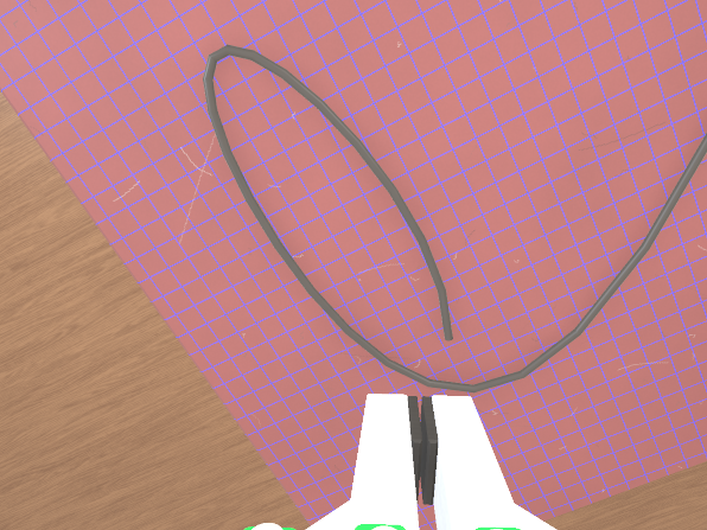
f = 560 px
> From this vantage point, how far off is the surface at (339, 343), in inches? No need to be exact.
9
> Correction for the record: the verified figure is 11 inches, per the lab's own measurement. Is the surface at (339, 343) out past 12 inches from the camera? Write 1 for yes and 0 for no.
0
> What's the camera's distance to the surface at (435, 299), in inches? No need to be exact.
11
